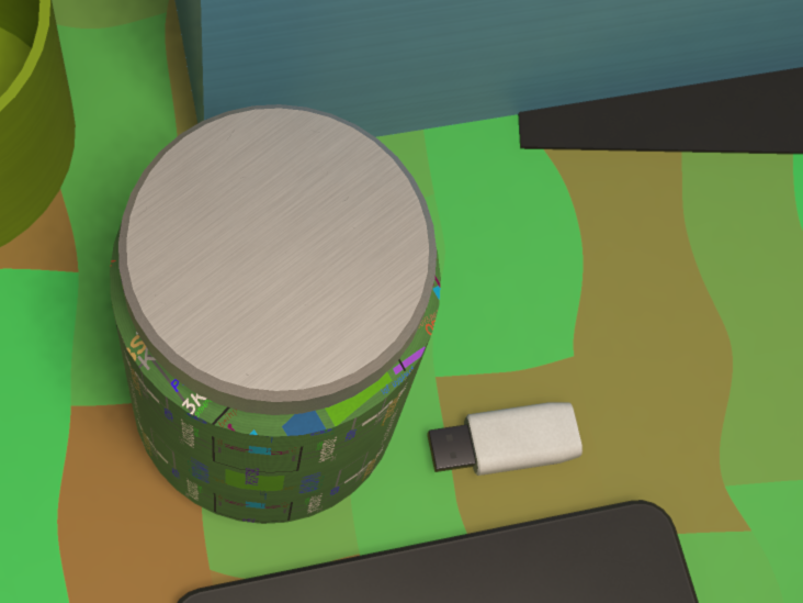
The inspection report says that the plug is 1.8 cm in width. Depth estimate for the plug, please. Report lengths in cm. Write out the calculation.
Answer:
True span ~ 1.8 cm (given)
Edges: (499, 409), (508, 470)
Span in the image = sqrt((508 - 499)**2 + (470 - 409)**2) = 62 px
Focal length ~ 1570 px
Depth = focal length * true span / span in the image = 1570 * 1.8 / 62 = 45.6 cm
